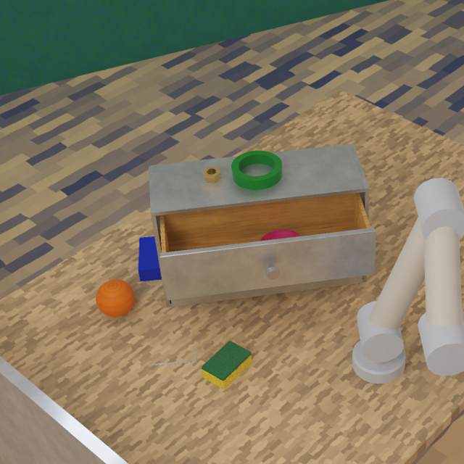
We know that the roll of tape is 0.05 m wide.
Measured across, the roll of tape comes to 0.05 m.
